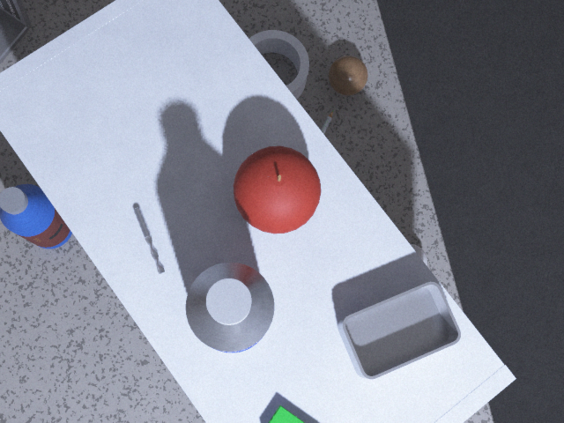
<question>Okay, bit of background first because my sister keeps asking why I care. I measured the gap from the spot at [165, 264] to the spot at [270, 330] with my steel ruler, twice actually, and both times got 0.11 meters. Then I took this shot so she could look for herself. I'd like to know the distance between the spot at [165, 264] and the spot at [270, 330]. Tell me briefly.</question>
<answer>Between the spot at [165, 264] and the spot at [270, 330], the distance is 0.11 meters.</answer>
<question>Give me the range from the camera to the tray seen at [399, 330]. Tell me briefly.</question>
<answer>The z-distance from the camera to the tray seen at [399, 330] is 0.62 meters.</answer>
